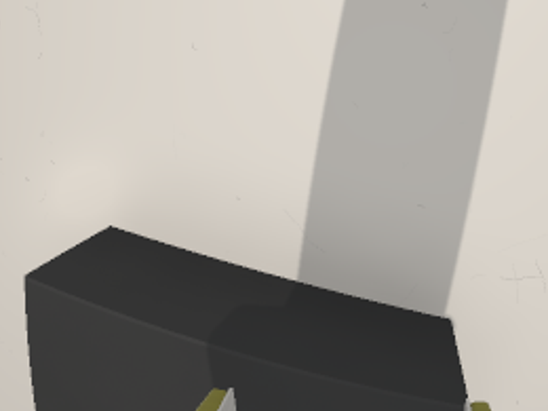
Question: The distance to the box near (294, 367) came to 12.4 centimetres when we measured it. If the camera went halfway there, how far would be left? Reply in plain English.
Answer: It works out to 6.2 centimetres.

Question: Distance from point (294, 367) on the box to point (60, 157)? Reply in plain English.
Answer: Straight line: 12.3 centimetres.

